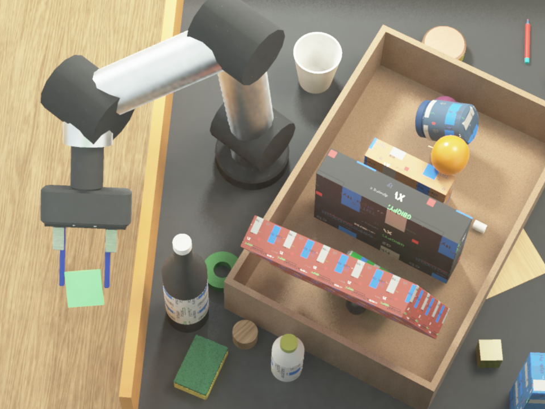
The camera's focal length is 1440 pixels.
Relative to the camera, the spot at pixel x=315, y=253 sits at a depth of 8 ft.
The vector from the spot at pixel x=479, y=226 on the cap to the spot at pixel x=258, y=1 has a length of 2 ft.
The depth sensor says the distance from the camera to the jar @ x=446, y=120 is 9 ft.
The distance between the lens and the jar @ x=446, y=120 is 9 ft.
